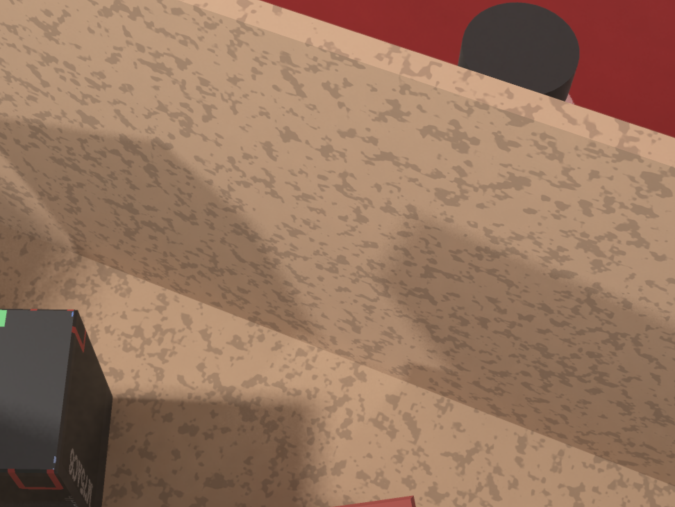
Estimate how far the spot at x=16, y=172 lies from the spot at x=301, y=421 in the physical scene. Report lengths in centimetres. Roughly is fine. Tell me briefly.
Around 13 cm, point to point.
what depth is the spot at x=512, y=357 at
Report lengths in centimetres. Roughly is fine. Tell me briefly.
I'd say 36 cm.
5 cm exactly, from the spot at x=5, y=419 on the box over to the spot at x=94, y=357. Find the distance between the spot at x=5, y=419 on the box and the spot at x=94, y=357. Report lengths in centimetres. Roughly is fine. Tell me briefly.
I'll go with the given 5 cm.
